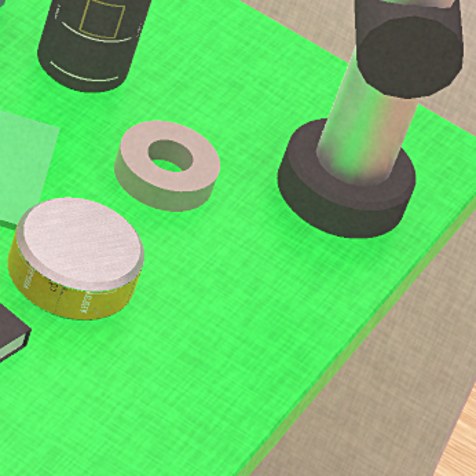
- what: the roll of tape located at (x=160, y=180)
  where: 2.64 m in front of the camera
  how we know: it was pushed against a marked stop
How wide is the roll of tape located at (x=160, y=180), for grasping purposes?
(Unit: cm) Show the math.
Distance from the camera = 264.0 cm (your figure)
Edge pixels: (118, 149), (214, 183)
Size in pixels = sqrt((214 - 118)**2 + (183 - 149)**2) = 102 px
Focal length ~ 3090 px
Real size = distance from the camera * size in pixels / focal length = 264.0 * 102 / 3090 = 8.7 cm
